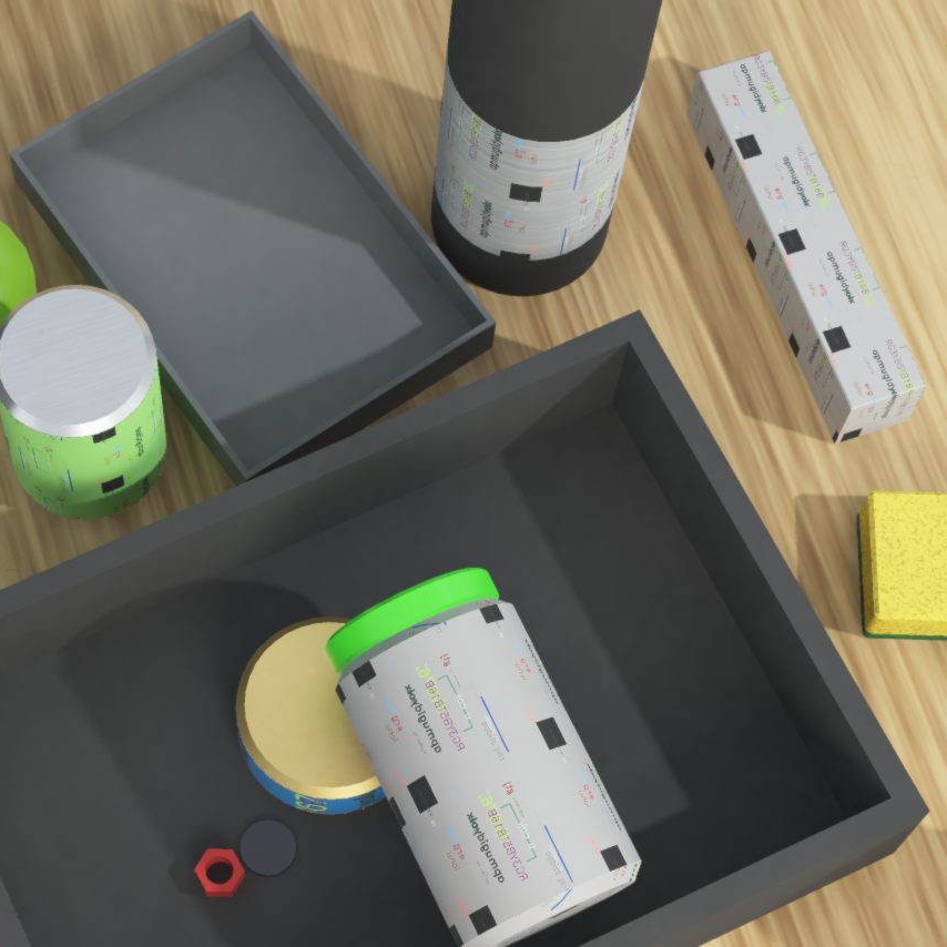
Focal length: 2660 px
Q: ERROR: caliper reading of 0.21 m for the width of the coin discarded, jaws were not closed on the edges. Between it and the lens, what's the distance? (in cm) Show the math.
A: True span ≈ 2.5 cm
Edges: (248, 828), (287, 867)
Span in pixels = √((287 - 248)² + (867 - 828)²) = 55 px
Distance = focal length × true span / span in pixels = 2660 × 2.5 / 55 = 120.9 cm
